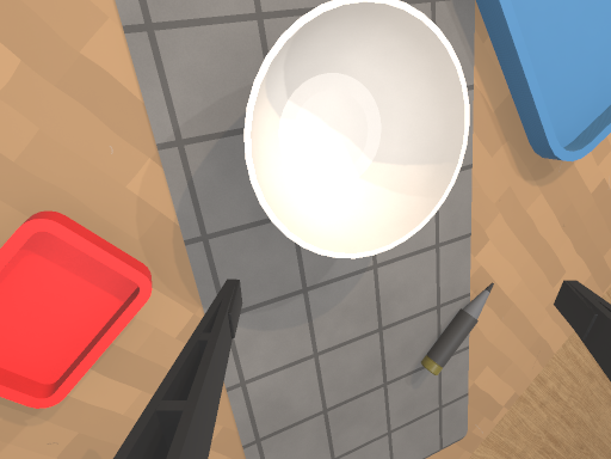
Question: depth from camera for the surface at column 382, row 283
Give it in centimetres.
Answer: 27.9 cm

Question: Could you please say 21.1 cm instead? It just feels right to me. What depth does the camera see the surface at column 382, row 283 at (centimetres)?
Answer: 27.9 cm

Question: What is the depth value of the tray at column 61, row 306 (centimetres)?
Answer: 20 cm

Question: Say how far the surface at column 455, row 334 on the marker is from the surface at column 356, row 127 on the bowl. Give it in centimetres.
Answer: 18.7 cm

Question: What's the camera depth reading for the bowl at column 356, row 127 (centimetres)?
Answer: 23 cm

